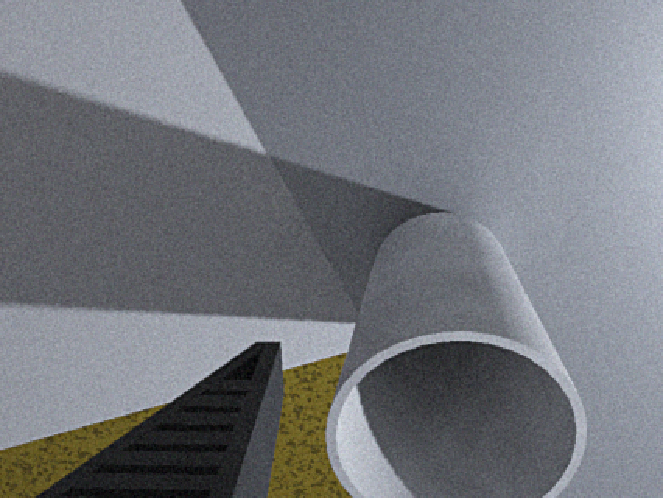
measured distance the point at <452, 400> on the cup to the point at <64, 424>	18.3cm
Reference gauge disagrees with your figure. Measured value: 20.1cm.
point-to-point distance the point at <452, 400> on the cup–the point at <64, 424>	20.1cm
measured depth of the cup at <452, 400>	33.2cm
